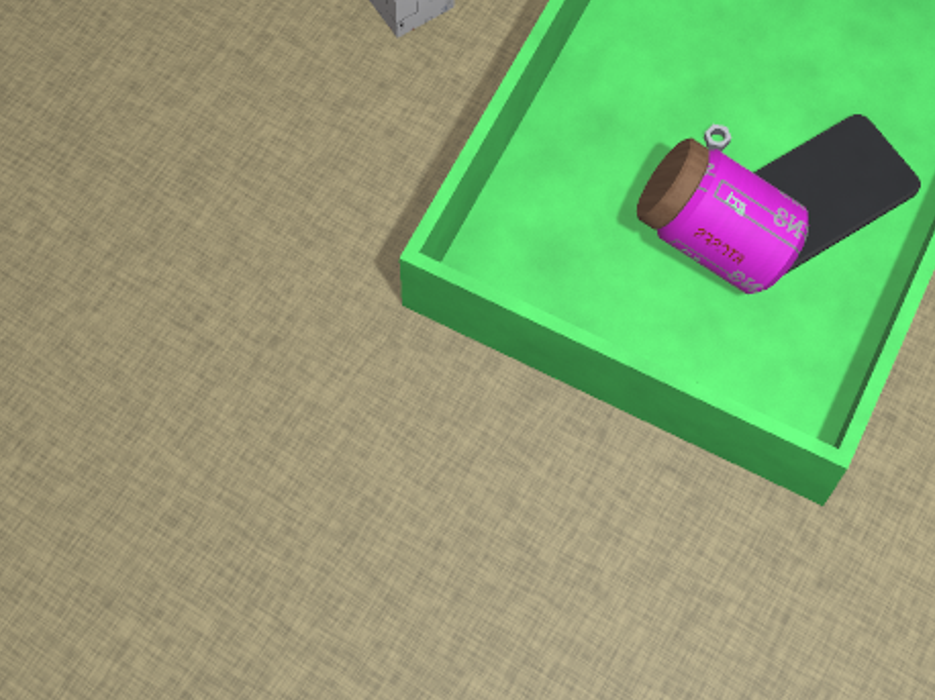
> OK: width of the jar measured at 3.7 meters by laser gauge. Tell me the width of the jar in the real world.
I think there's been a mix-up: it looks like 0.066 meters, not 3.7 meters.
